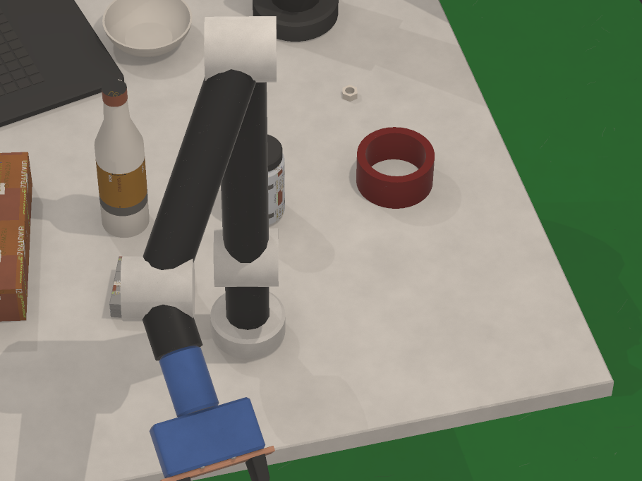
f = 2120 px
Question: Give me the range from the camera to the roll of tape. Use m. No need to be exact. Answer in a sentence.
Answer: Seen from the camera, the roll of tape lies at a depth of 2.6 meters.

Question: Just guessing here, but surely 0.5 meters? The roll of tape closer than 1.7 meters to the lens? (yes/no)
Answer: No.

